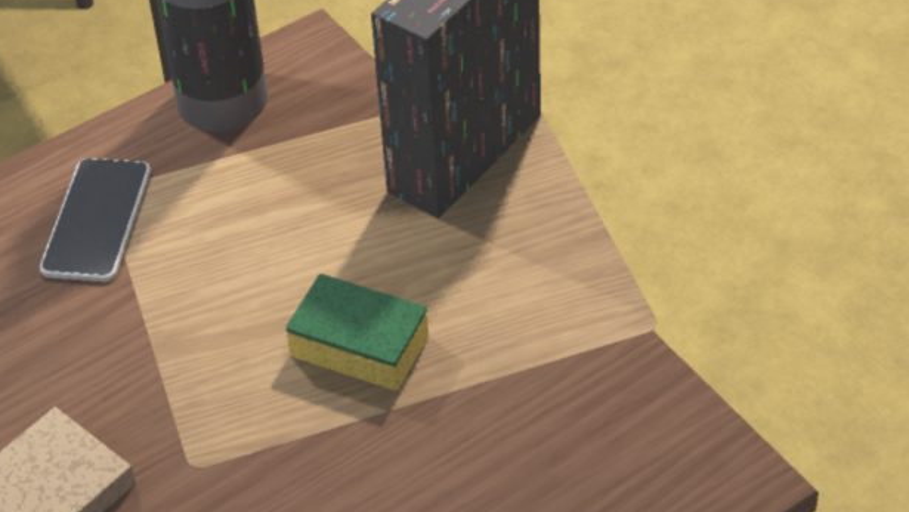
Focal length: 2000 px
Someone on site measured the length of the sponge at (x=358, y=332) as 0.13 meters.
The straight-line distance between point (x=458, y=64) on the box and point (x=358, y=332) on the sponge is 0.29 meters.
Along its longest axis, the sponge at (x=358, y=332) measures 0.13 meters.
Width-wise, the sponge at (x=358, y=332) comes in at 0.09 meters.
